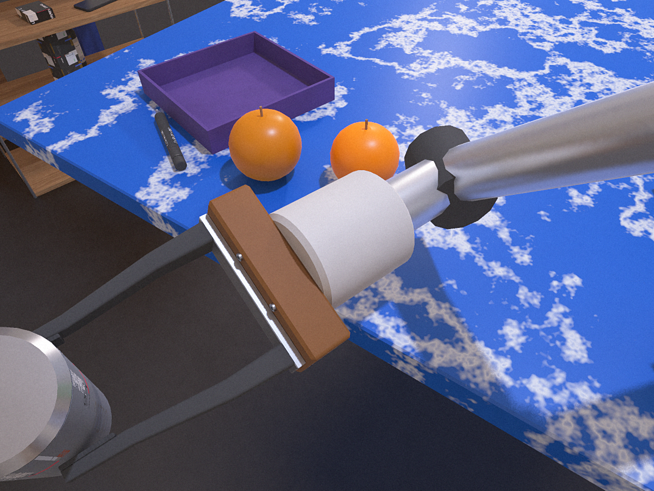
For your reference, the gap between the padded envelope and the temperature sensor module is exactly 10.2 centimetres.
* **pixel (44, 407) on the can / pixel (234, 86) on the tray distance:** 52.5 centimetres
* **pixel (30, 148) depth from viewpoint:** 57.4 centimetres
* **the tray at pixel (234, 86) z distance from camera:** 62.6 centimetres
